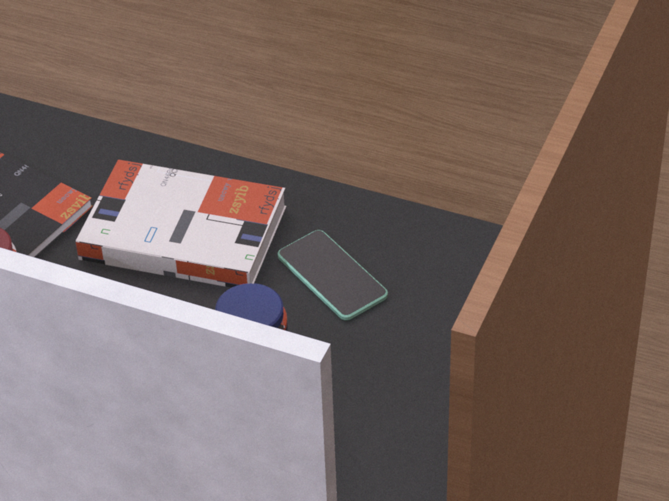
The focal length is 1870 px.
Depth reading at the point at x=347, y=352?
7.2 ft
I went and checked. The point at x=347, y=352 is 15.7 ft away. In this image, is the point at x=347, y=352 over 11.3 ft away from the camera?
yes
